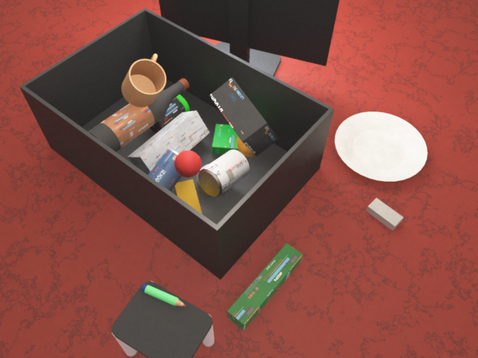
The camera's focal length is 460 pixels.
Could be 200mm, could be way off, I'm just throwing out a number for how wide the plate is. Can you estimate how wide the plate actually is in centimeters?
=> ~24 centimetres
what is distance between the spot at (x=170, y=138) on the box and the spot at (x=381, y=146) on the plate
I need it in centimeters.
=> ~56.3 centimetres
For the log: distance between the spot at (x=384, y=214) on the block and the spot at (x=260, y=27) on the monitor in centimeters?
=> ~61.8 centimetres
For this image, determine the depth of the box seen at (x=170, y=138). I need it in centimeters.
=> ~113.4 centimetres
